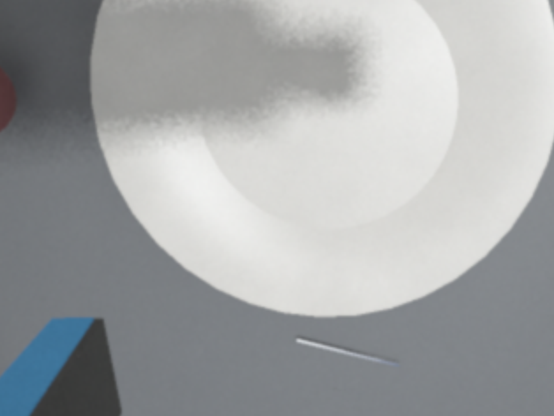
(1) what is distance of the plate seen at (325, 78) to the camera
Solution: 364 mm
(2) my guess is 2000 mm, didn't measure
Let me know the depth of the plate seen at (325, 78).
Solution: 364 mm
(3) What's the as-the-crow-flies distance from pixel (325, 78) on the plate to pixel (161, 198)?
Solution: 112 mm
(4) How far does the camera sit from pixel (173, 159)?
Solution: 380 mm
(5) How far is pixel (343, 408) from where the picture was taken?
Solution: 439 mm
